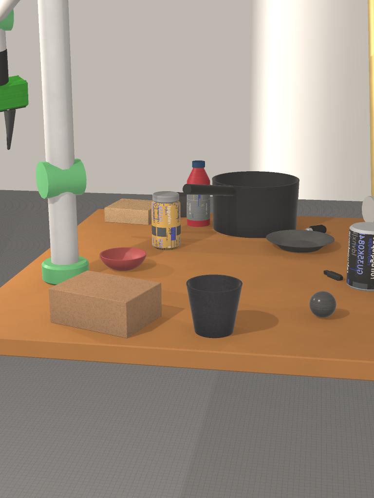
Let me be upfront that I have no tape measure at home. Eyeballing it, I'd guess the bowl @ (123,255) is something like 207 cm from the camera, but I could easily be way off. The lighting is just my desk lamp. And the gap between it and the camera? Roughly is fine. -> About 151 cm
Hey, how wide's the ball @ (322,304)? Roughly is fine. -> About 4 cm
